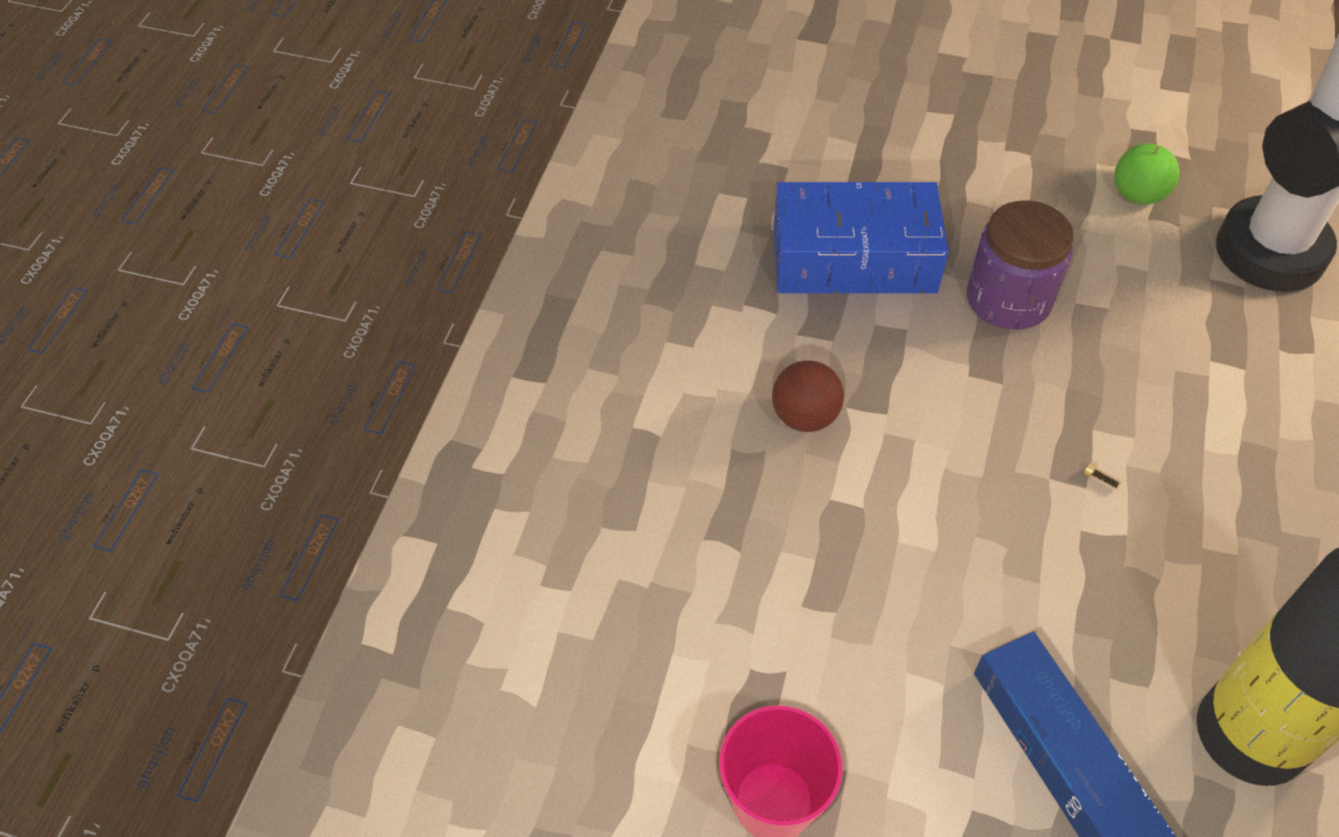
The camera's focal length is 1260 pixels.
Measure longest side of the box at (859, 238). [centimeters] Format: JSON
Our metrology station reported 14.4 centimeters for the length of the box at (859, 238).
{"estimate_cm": 14.4}

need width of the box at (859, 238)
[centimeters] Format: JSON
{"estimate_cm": 9.7}

